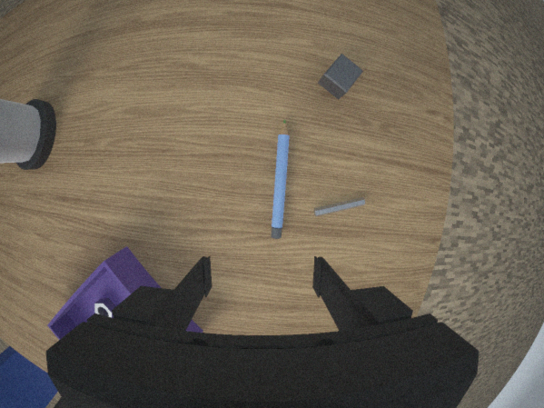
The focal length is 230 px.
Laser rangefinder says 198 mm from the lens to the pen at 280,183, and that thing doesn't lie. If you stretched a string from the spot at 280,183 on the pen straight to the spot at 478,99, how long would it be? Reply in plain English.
I get 1442 mm.

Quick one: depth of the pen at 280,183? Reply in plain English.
198 mm.

